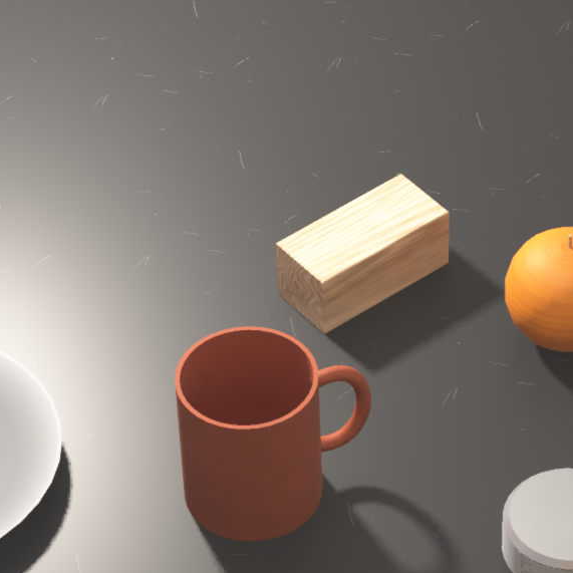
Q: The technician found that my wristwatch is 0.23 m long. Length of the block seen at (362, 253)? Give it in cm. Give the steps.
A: Depth ≈ 213.1 cm
Endpoints: (284, 297), (442, 207)
Size in pixels = sqrt((442 - 284)^2 + (297 - 207)^2) = 182 px
Focal length ≈ 3140 px
Actual size = depth * size in pixels / focal length = 213.1 * 182 / 3140 = 12.4 cm
